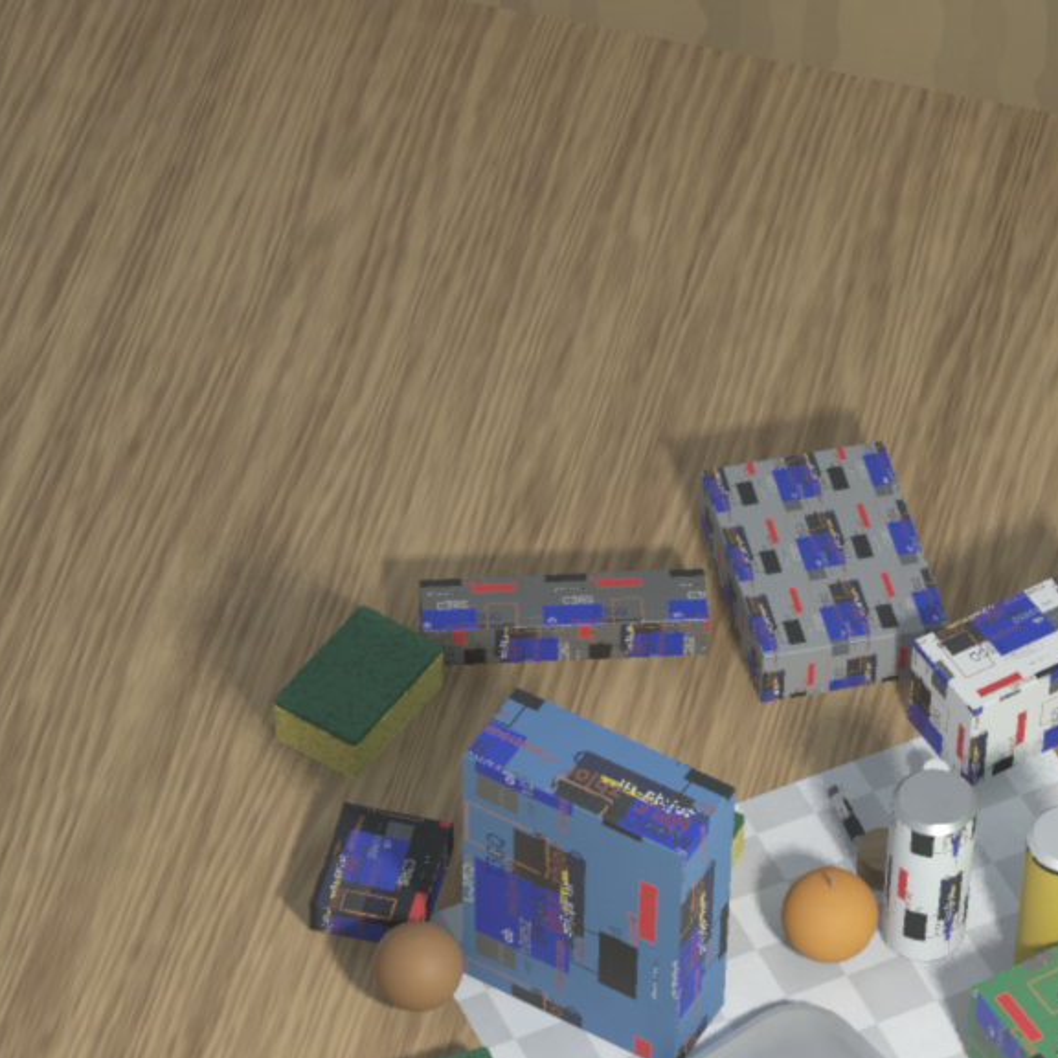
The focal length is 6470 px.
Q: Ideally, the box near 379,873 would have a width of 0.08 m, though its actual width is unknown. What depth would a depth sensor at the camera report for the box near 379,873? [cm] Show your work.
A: Physical span: about 7.5 cm
Edges: (324, 865), (439, 888)
Apparent span = sqrt((439 - 324)^2 + (888 - 865)^2) = 117 px
Depth = focal length * physical span / apparent span = 6470 * 7.5 / 117 = 414.7 cm
